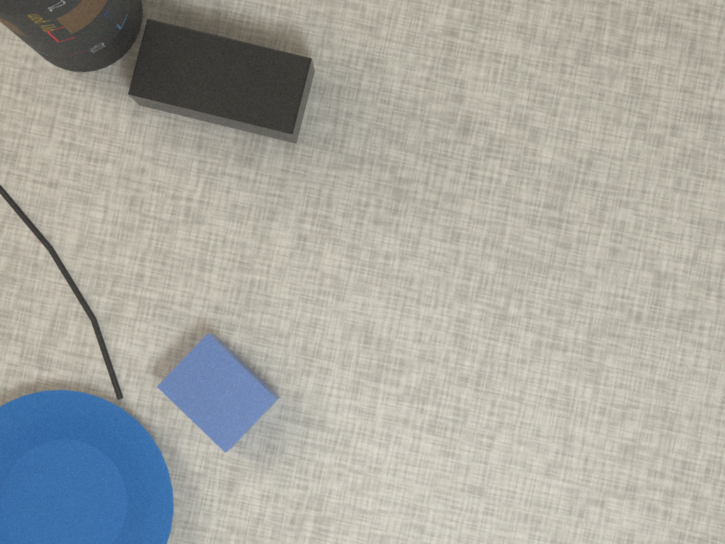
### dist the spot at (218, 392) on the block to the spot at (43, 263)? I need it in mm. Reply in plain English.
approx 142 mm

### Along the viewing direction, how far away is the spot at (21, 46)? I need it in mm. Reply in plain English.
It's about 847 mm away.

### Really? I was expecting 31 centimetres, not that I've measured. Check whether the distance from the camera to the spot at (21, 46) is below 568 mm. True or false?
false

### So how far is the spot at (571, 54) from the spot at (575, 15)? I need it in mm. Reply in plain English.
Roughly 25 mm.

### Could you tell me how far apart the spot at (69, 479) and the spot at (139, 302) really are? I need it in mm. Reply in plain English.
That's roughly 117 mm.

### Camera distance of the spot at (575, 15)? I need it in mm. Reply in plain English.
The depth is 843 mm.

